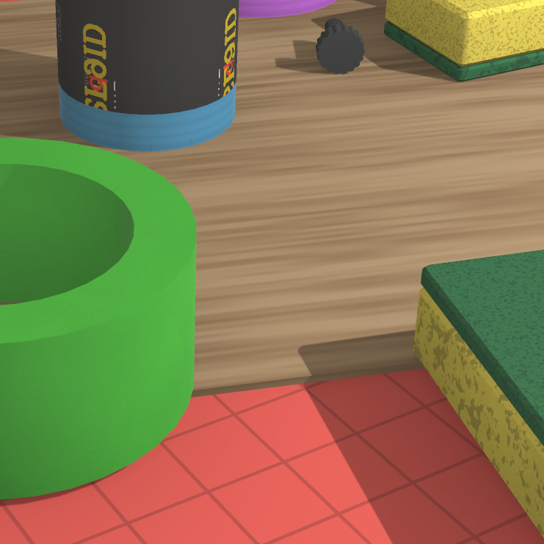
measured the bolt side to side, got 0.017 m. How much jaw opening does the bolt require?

That's given as 0.017 m.

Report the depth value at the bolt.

Depth: 0.51 m.

